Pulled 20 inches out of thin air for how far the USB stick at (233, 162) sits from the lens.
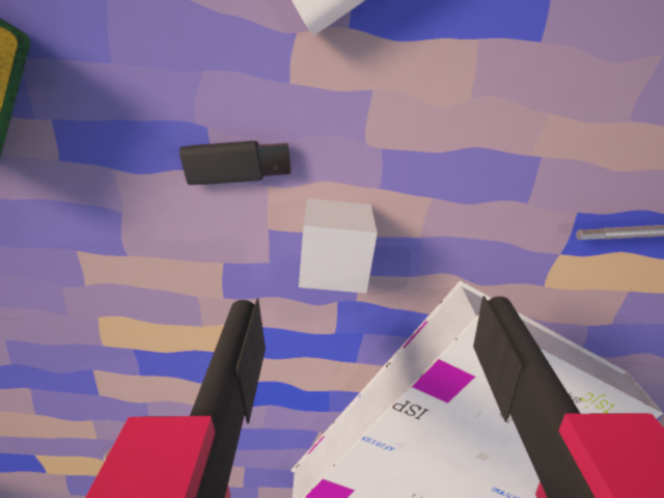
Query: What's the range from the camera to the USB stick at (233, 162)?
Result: Approx. 6.3 inches.
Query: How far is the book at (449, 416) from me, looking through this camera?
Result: Approx. 7.9 inches.
